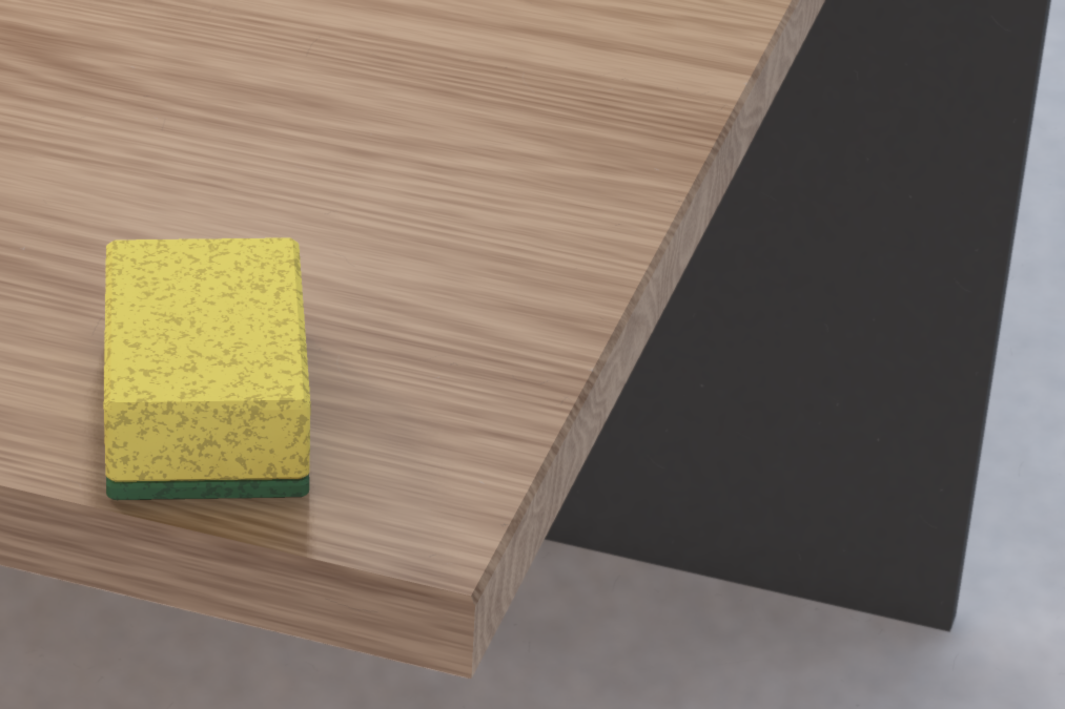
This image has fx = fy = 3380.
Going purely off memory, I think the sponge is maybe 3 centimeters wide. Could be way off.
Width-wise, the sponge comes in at 6 centimeters.
